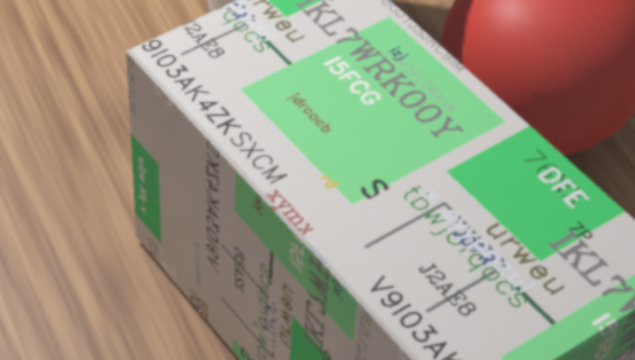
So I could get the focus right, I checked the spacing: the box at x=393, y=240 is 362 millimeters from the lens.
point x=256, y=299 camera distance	399 millimeters
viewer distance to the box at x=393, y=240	362 millimeters
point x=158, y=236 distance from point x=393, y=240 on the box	97 millimeters
